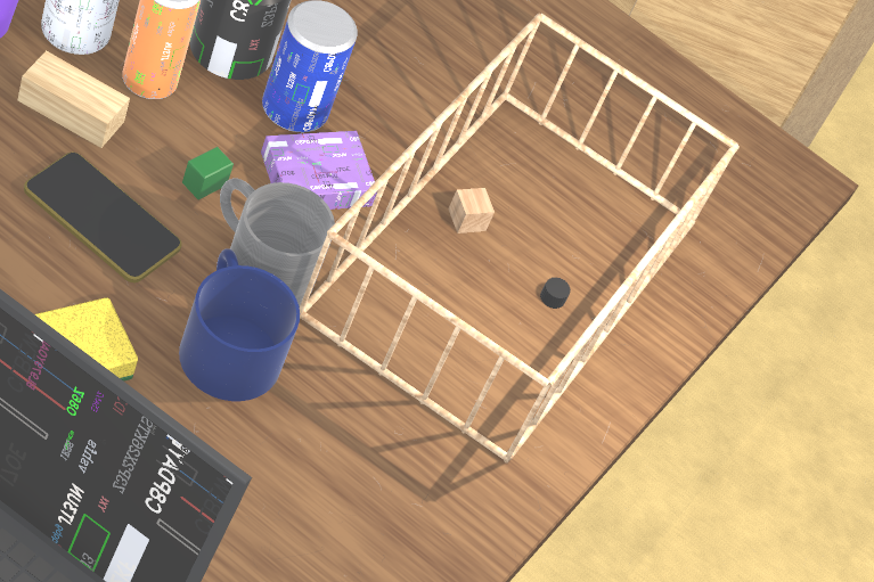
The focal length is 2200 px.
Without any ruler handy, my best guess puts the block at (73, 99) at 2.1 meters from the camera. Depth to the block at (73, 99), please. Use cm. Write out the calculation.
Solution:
Actual span ≈ 5.2 cm
Endpoints: (59, 124), (87, 74)
Span in pixels = √((87 - 59)² + (124 - 74)²) = 57 px
Distance = focal length · actual span / span in pixels = 2200 · 5.2 / 57 = 200.7 cm
